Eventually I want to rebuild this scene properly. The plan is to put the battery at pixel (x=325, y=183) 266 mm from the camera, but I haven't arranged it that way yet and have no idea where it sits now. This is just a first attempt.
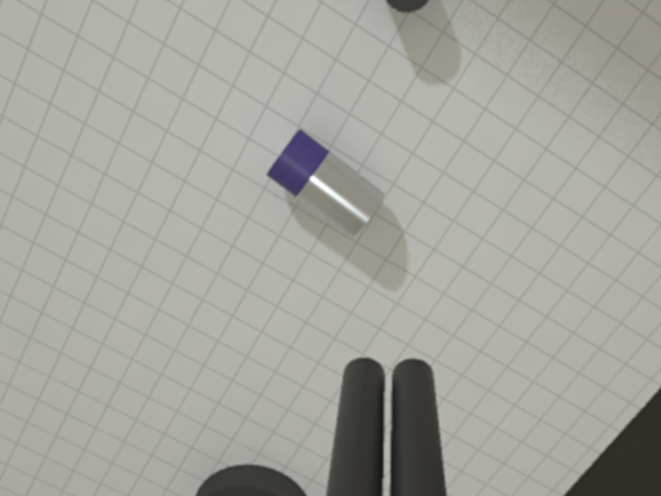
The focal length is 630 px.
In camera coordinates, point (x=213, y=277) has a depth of 411 mm.
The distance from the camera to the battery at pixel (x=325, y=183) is 351 mm.
